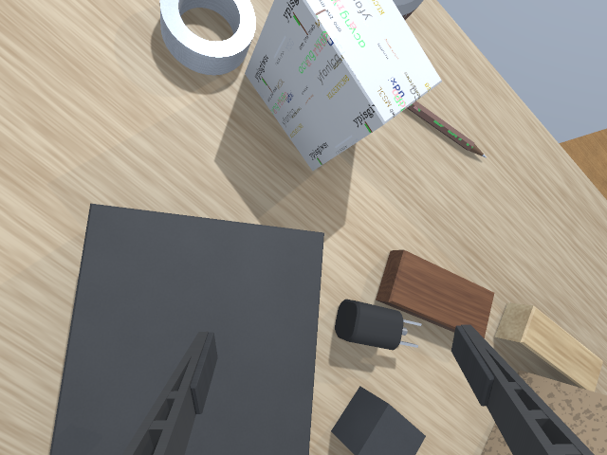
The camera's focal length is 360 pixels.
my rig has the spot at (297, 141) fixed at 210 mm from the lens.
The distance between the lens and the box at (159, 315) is 143 mm.
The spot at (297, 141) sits 210 mm from the camera.
